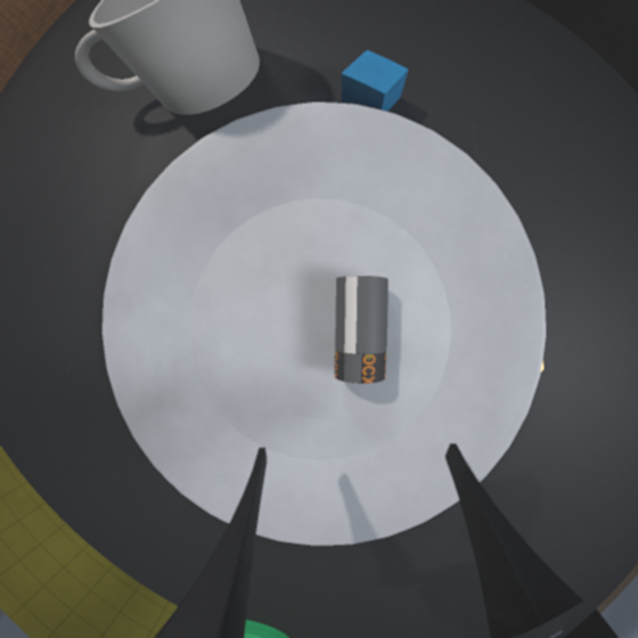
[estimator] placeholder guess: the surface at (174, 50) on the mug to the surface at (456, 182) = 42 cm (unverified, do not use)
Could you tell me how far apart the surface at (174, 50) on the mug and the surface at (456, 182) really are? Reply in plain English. Around 17.4 cm, point to point.
